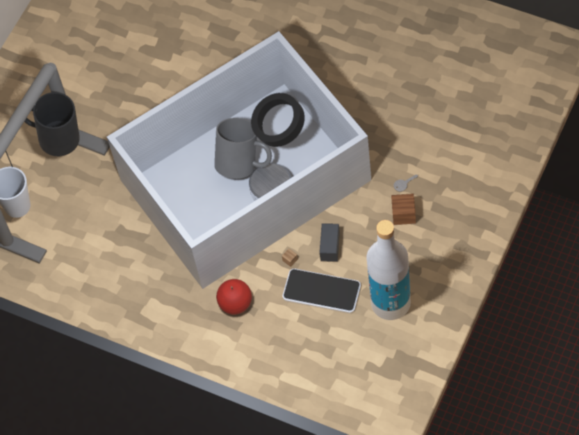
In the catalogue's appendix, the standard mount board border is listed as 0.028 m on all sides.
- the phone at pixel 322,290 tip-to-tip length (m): 0.14
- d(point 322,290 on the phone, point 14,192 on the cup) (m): 0.63
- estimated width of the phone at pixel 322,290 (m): 0.07
